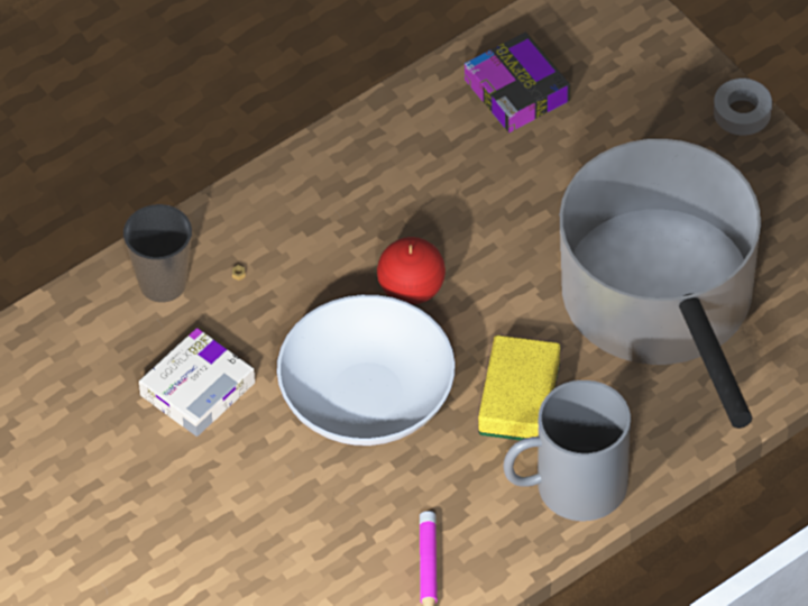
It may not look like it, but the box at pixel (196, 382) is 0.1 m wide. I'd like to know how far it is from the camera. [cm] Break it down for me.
True size = 10.0 cm (your figure)
Endpoints: (164, 412), (229, 351)
Size in pixels = √((229 − 164)² + (412 − 351)²) = 89 px
Focal length ≈ 4750 px
Distance = focal length × true size ÷ size in pixels = 4750 × 10.0 ÷ 89 = 533.7 cm
